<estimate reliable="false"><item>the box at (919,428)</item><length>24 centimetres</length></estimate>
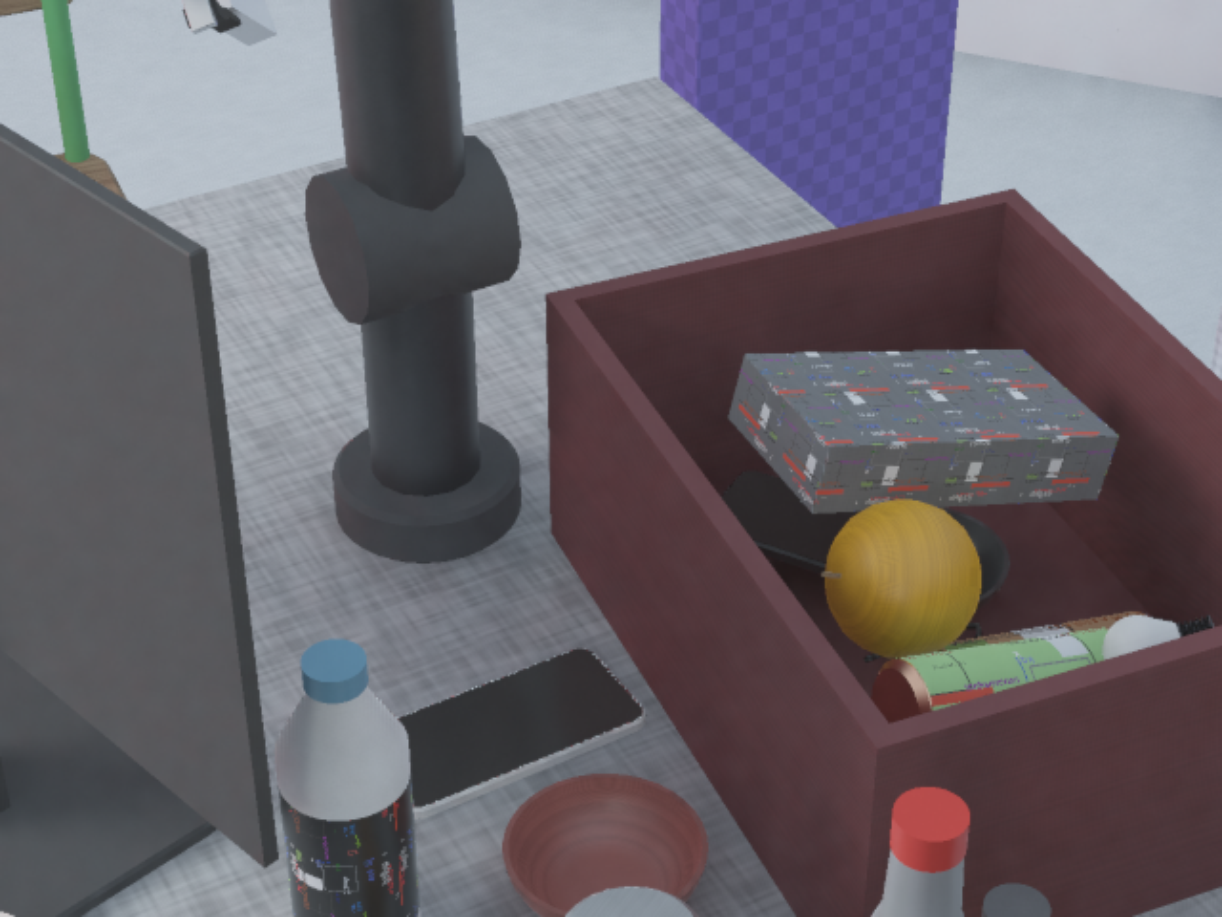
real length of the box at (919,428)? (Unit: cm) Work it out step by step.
Depth ≈ 129.5 cm
Endpoints: (744, 434), (1106, 426)
Span in the image = √((1106 - 744)² + (434 - 426)²) = 362 px
Focal length ≈ 2450 px
Physical span = depth × span in the image / focal length = 129.5 × 362 / 2450 = 19.1 cm
